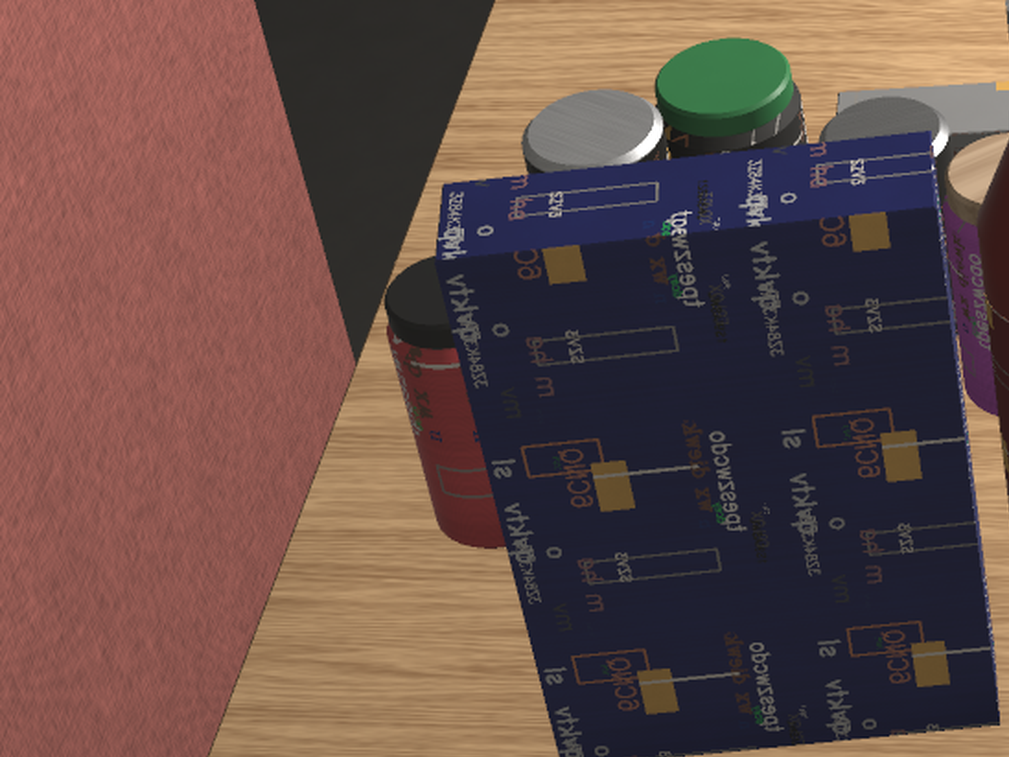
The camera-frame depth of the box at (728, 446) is 1.47 meters.
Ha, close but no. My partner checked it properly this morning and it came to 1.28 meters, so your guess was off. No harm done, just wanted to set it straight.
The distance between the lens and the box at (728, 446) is 1.28 meters.
